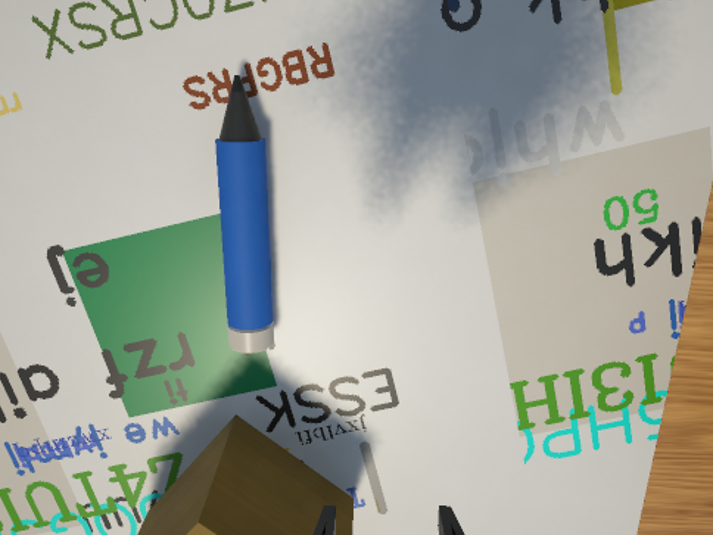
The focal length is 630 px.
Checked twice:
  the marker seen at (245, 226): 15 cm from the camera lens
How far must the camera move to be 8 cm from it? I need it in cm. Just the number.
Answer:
7
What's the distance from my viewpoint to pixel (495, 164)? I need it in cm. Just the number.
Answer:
16
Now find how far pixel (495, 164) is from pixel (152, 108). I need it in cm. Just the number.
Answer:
9
